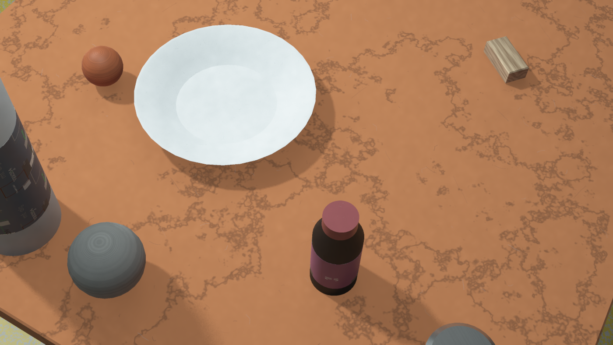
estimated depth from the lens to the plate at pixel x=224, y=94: 815 mm.
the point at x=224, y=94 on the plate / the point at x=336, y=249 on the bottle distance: 262 mm.
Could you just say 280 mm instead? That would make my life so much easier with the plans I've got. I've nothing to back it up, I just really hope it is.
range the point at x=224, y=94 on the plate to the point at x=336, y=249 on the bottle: 262 mm.
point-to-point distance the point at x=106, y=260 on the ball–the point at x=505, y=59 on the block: 475 mm.
